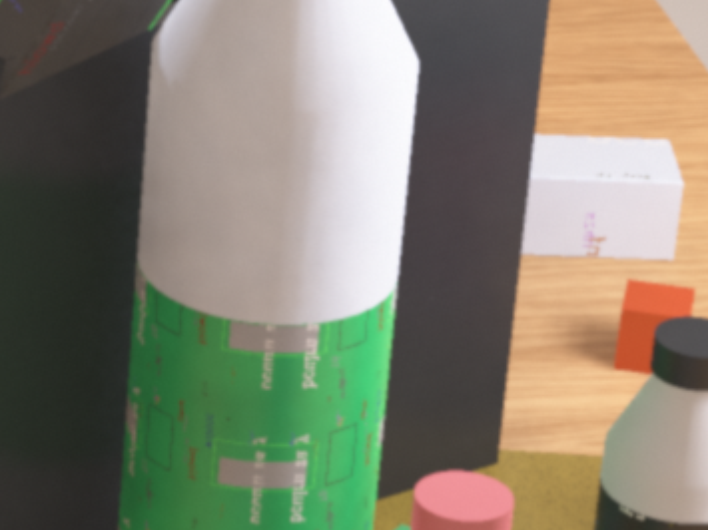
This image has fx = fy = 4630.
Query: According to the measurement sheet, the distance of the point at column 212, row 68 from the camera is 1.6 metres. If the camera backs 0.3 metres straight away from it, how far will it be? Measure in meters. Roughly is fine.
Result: 1.9
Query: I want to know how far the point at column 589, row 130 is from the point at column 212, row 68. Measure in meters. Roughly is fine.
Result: 0.6
